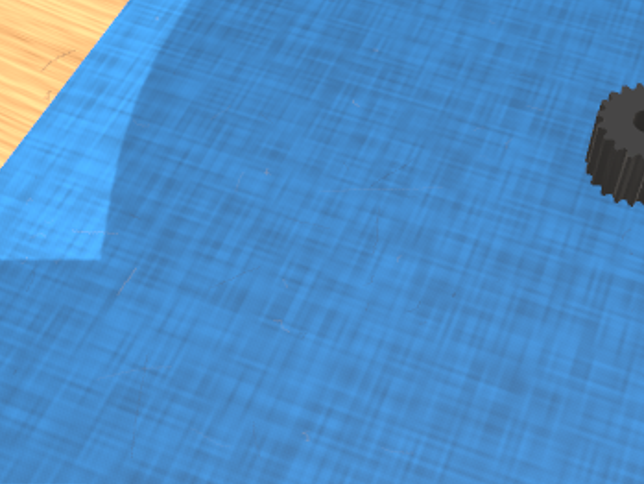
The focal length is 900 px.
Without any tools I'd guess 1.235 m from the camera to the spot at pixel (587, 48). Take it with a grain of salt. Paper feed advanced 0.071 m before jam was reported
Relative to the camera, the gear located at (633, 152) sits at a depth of 0.199 m.
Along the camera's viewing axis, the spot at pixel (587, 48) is 0.241 m out.
